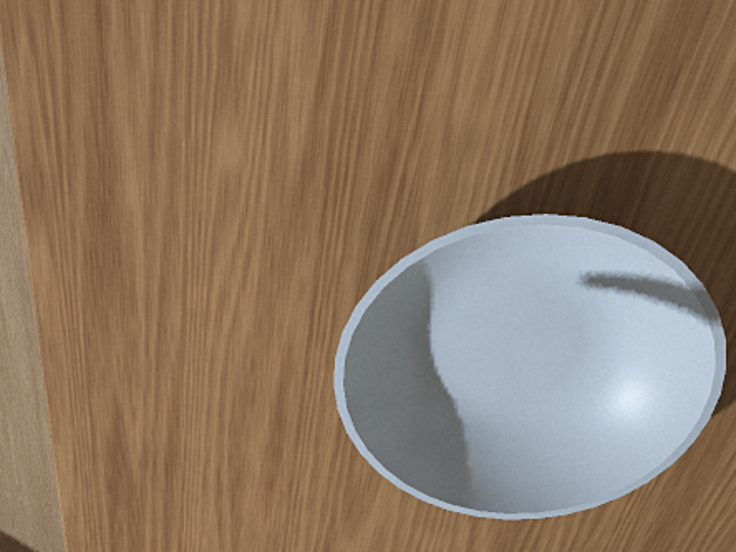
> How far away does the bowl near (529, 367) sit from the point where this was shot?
The distance between the lens and the bowl near (529, 367) is 21.1 centimetres.
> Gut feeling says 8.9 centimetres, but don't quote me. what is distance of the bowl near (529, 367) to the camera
The camera sees the bowl near (529, 367) at a depth of 21.1 centimetres.
